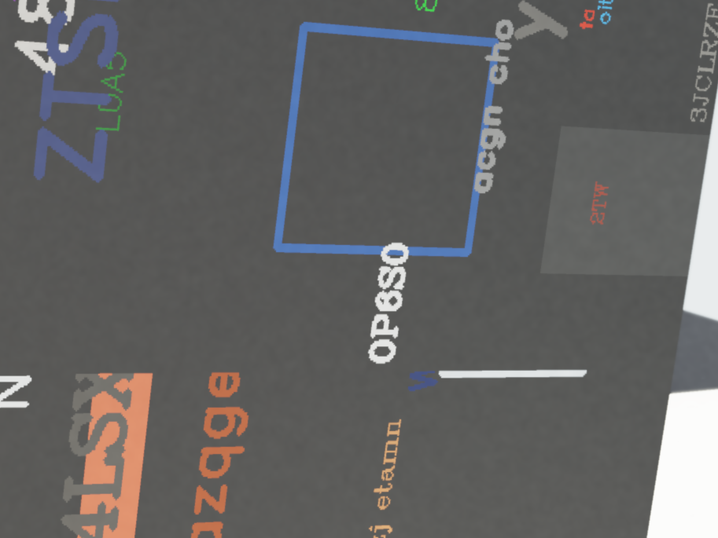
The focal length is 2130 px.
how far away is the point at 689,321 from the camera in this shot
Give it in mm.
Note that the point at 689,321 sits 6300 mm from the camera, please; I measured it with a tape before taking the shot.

6300 mm.

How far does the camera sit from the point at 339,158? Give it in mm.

410 mm.

